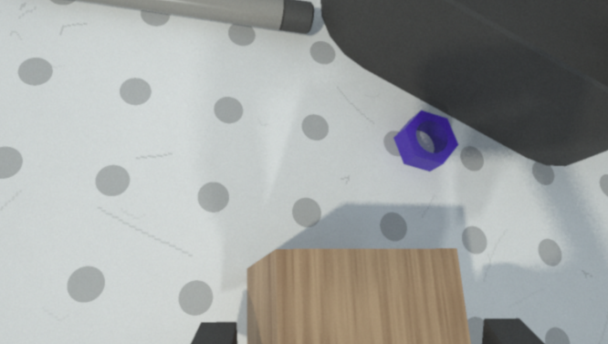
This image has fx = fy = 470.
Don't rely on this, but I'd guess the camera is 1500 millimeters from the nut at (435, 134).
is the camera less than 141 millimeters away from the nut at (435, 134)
Nope
